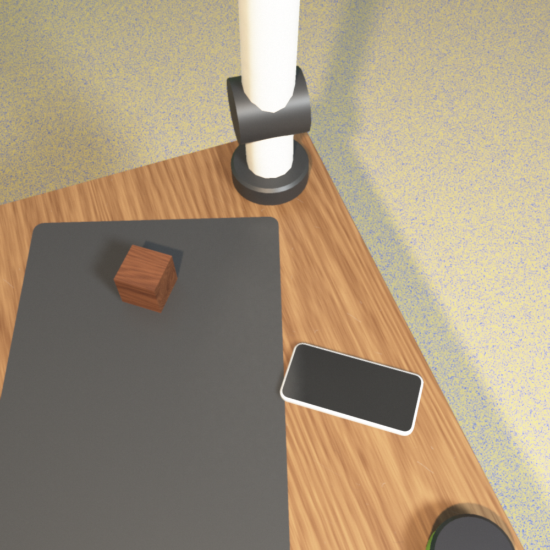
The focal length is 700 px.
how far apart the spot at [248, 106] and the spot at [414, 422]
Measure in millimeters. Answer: roughly 408 mm
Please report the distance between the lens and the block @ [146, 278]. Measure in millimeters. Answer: roughly 826 mm
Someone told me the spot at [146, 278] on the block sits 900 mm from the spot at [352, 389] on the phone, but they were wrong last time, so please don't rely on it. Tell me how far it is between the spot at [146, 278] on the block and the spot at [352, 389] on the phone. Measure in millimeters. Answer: roughly 274 mm
